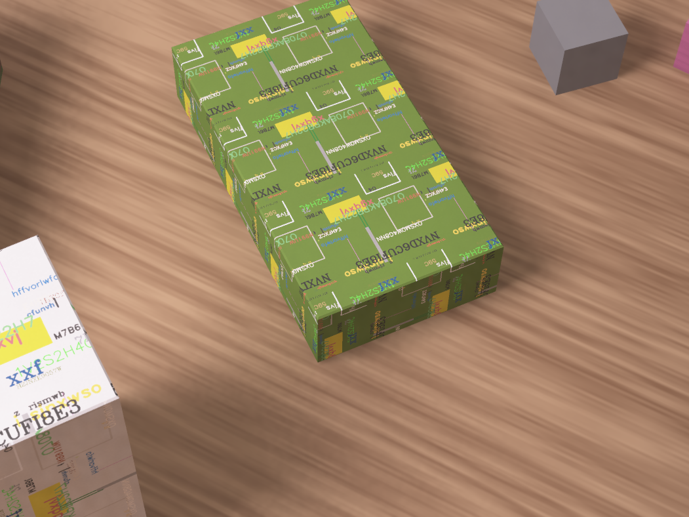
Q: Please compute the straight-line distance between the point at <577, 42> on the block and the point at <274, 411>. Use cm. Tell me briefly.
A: It's about 23.5 centimeters.
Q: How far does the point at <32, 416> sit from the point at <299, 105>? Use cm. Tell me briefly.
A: Looks like 24.9 centimeters.
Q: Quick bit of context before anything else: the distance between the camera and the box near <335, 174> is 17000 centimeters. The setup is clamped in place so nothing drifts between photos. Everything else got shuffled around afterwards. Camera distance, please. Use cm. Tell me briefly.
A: 17000 centimeters can't be right. It looks like about 68.7 centimeters.
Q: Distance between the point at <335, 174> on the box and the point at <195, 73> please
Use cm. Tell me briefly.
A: approx 8.9 centimeters
